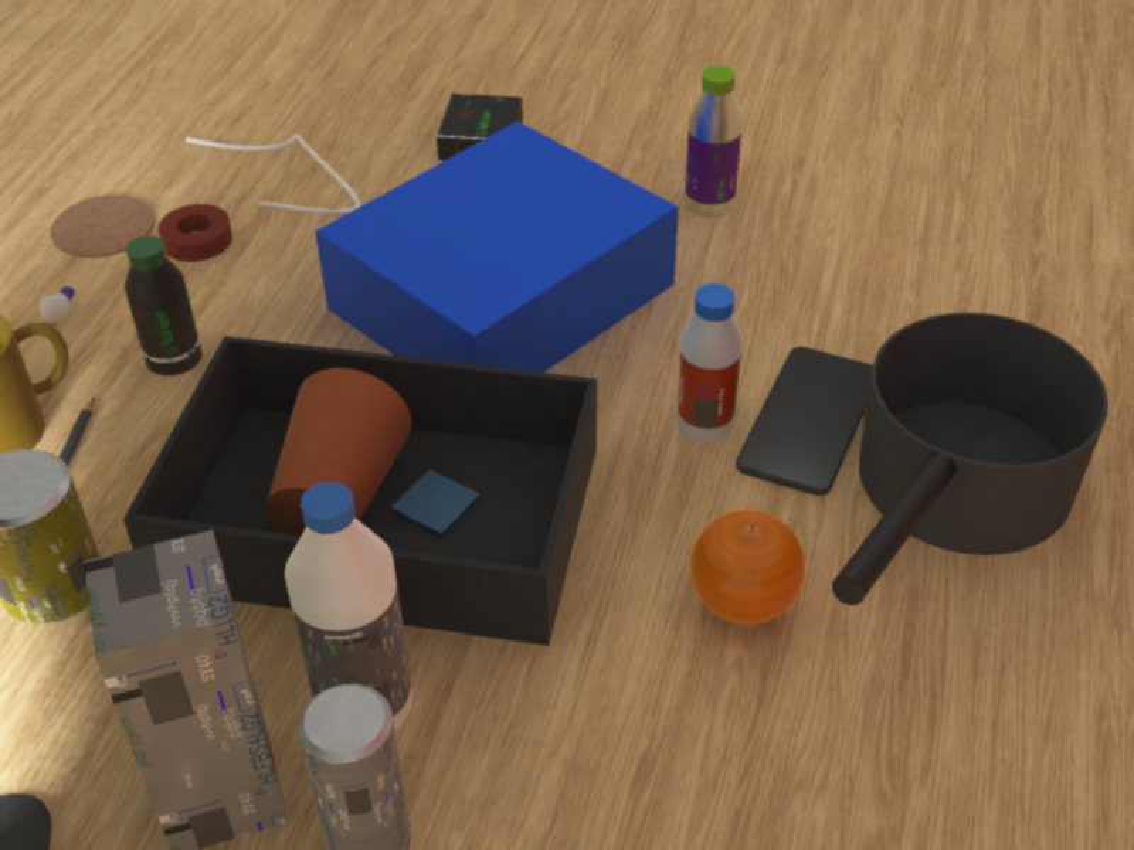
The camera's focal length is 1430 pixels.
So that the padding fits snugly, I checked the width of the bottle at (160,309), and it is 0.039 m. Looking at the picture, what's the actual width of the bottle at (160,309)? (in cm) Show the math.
Real size ~ 3.9 cm (given)
There's nothing to calculate: the width is 3.9 cm.
